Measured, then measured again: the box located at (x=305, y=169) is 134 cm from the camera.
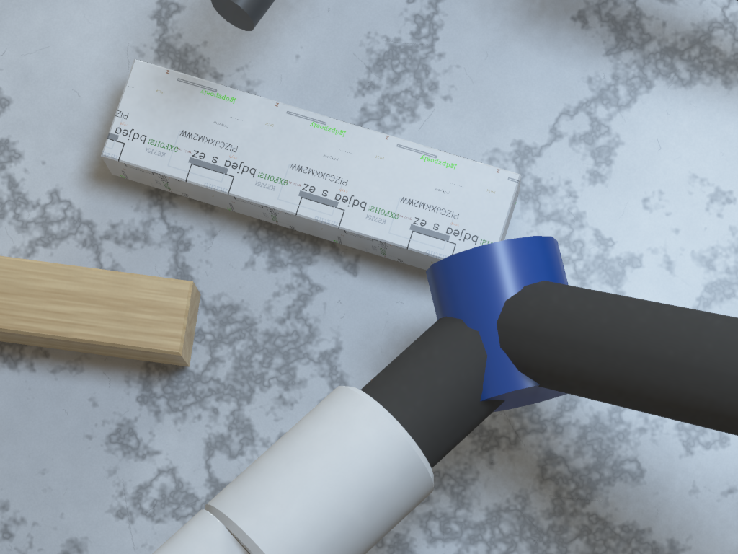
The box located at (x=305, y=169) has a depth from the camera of 134 cm.
